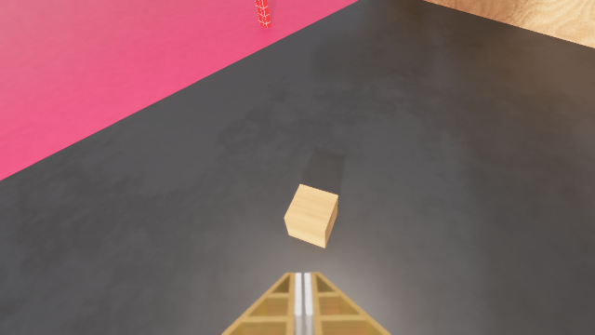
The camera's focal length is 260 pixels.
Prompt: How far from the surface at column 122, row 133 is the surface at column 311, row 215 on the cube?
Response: 30.1 cm

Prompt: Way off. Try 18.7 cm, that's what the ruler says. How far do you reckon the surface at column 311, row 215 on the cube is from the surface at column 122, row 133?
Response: 18.7 cm

